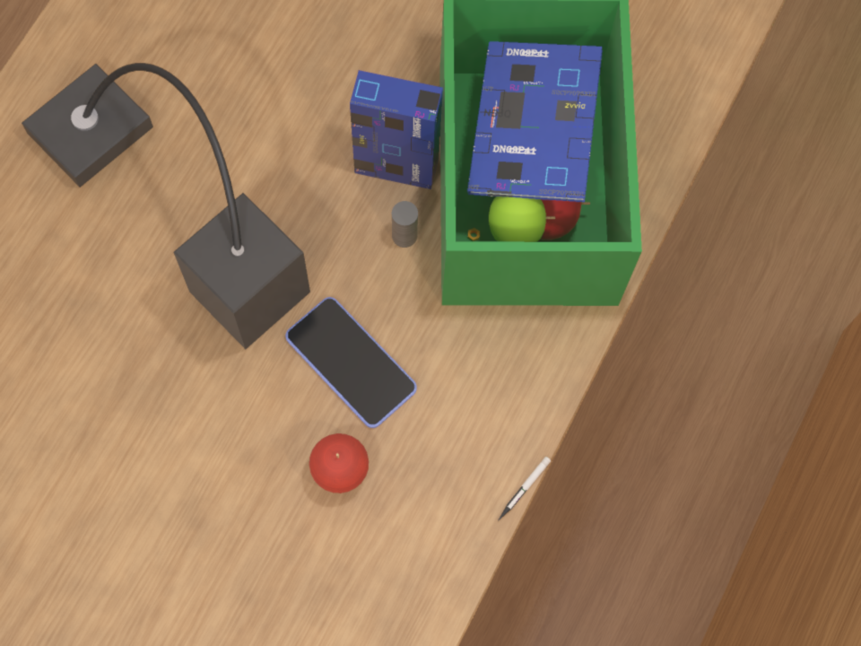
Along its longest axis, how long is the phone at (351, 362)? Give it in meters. 0.15 metres
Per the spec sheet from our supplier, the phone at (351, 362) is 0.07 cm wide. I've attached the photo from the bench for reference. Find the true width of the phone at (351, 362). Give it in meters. About 0.07 metres, going by the photo. Is 0.07 cm a typo?
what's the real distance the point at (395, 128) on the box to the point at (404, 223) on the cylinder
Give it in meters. 0.11 metres
